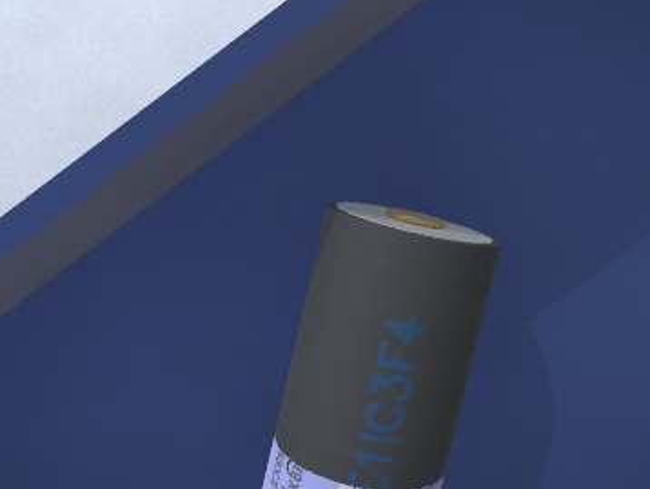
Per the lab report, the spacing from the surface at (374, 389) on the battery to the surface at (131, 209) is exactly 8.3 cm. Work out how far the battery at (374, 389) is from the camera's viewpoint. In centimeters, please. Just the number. 18.1
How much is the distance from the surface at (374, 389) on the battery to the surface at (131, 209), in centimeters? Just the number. 8.3
